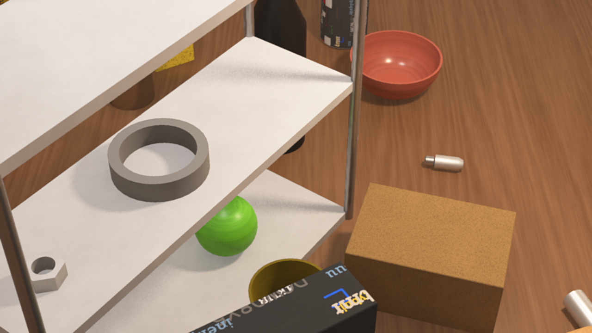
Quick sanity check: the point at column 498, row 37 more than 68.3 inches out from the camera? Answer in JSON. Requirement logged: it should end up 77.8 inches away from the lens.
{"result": false}
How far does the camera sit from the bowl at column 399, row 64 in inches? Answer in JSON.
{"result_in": 54.8}
